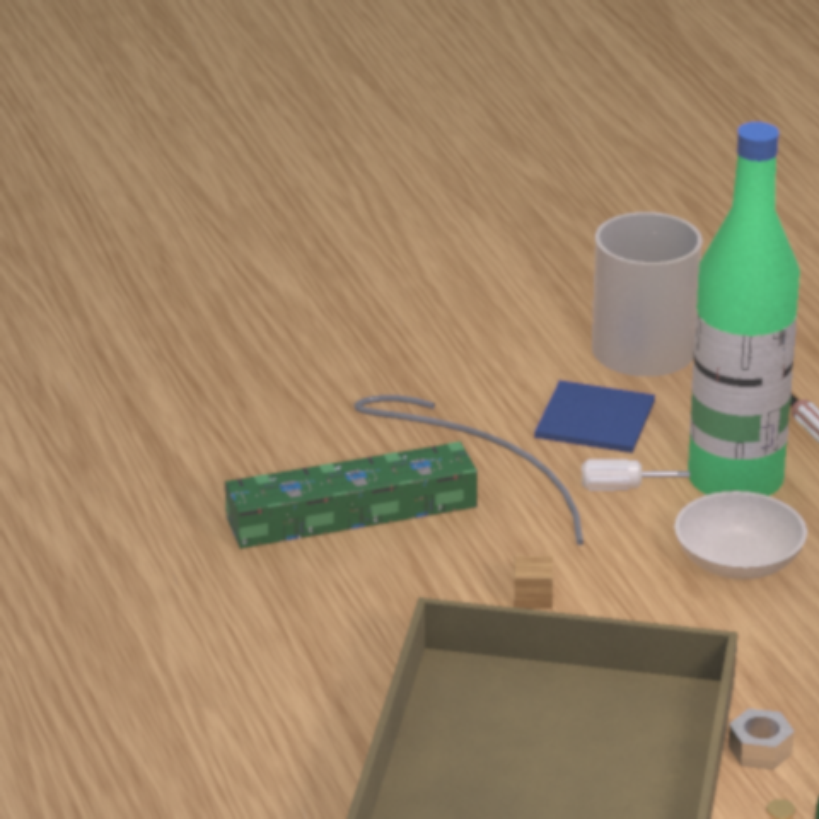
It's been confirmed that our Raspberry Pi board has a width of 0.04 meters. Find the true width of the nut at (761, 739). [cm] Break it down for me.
Depth: about 206.1 cm
Opposite edges: (729, 738), (792, 738)
Size in pixels = 792 - 729 = 63 px
Focal length: about 3030 px
Actual size = depth * size in pixels / focal length = 206.1 * 63 / 3030 = 4.3 cm
